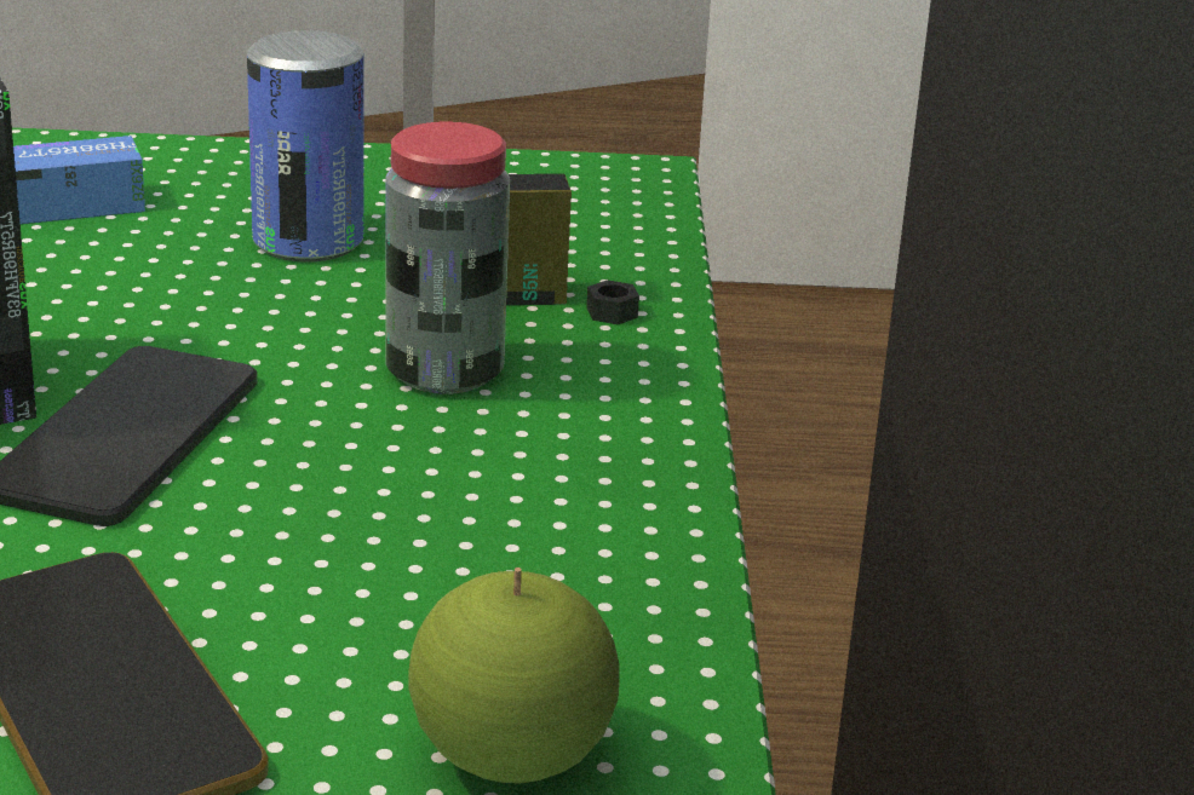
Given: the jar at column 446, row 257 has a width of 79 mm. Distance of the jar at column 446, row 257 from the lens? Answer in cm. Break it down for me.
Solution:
Physical size ≈ 7.9 cm (given)
Endpoints: (386, 256), (507, 259)
Apparent size = √((507 - 386)² + (259 - 256)²) = 121 px
Focal length ≈ 1840 px
Distance from the camera = focal length · physical size / apparent size = 1840 · 7.9 / 121 = 120.1 cm
